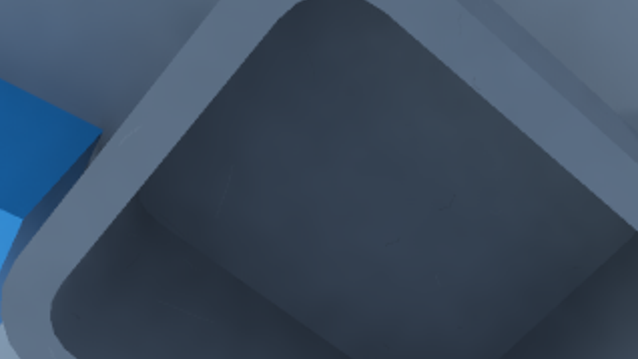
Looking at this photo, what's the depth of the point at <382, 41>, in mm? 175 millimetres
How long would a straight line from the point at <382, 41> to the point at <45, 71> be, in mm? 72 millimetres
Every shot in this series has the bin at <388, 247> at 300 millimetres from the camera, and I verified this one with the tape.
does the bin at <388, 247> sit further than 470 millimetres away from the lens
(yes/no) no
